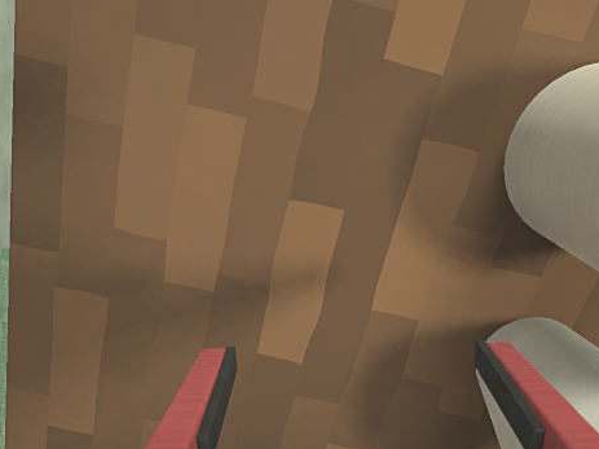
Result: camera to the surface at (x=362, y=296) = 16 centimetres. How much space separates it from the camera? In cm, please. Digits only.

16

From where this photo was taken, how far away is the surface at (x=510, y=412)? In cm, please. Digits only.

7.4

